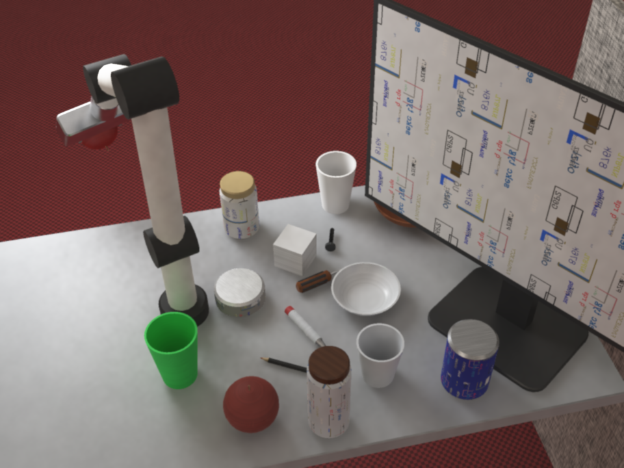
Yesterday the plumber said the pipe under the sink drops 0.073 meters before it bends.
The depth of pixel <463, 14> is 3.317 meters.
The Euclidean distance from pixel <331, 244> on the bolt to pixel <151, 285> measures 0.321 meters.
